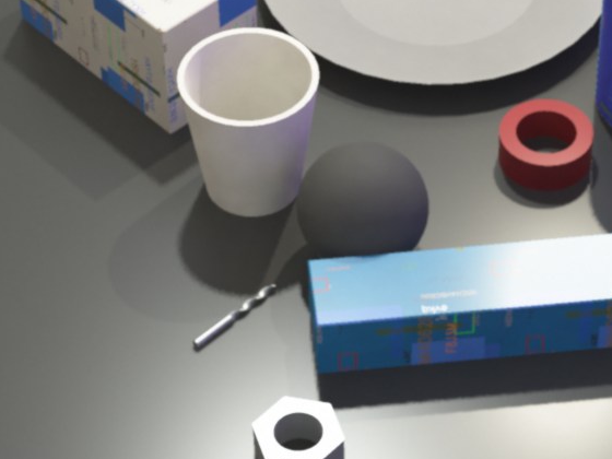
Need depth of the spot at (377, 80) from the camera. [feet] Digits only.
4.7
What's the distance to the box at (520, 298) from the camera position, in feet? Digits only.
4.2
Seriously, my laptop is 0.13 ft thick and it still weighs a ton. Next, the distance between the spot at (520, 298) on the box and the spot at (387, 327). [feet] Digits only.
0.2
